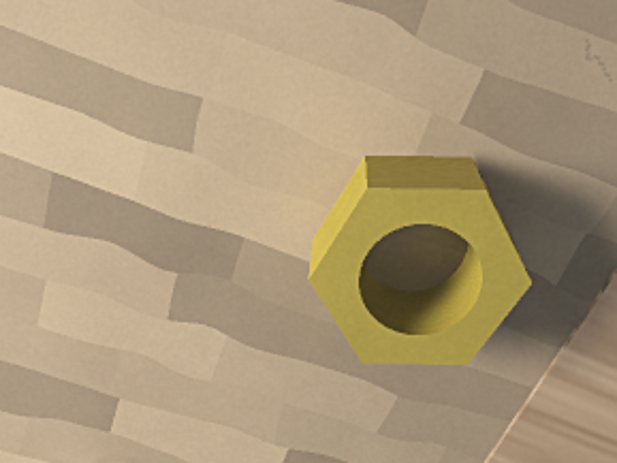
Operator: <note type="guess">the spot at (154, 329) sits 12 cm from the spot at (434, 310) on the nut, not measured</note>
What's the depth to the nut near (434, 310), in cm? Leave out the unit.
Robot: 17.6
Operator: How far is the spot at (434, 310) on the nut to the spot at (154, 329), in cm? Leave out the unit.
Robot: 6.6
